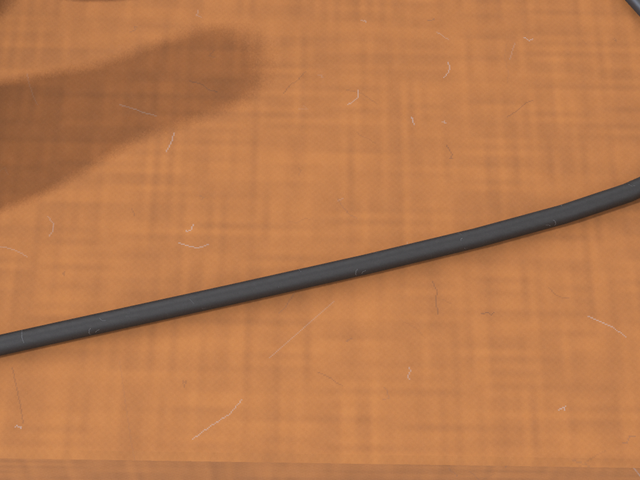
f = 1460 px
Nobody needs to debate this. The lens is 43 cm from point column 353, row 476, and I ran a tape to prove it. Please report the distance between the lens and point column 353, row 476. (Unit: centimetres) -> 43 cm
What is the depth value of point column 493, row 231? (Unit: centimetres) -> 45 cm
